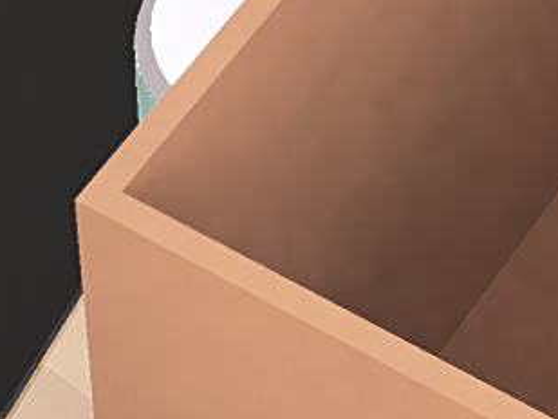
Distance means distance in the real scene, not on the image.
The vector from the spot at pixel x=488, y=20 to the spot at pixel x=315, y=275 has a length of 8cm.
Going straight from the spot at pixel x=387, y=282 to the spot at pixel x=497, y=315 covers 8cm.
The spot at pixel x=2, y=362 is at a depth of 190cm.
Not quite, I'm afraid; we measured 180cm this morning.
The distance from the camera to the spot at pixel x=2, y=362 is 180cm.
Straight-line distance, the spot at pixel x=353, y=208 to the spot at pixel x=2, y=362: 114cm.
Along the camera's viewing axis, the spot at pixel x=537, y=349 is 78cm out.
